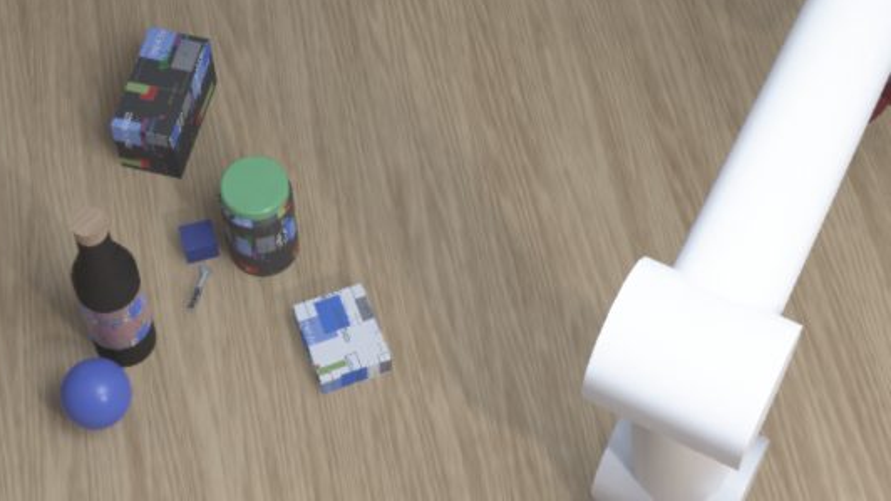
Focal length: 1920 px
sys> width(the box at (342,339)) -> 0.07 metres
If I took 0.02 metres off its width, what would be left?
0.05 metres
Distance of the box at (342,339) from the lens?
1.82 metres
